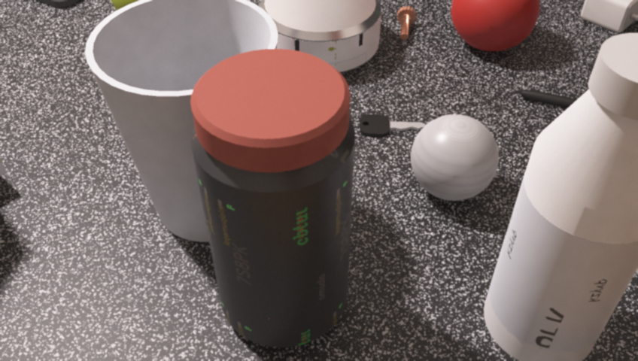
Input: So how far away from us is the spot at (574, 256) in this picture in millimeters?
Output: 235 mm.
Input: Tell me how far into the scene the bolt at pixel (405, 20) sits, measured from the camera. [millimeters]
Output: 476 mm.
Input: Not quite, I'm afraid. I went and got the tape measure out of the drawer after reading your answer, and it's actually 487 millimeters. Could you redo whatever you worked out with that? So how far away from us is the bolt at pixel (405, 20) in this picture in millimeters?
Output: 487 mm.
